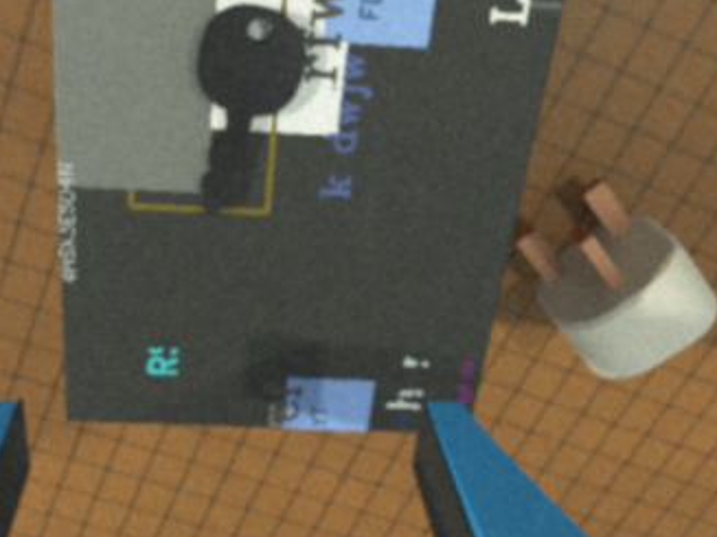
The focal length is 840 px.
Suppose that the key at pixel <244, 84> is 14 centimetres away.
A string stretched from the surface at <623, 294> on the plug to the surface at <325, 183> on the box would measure 10.7 centimetres.
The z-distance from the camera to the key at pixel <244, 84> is 14 centimetres.
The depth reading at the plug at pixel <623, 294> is 22.8 centimetres.
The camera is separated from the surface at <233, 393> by 17 centimetres.
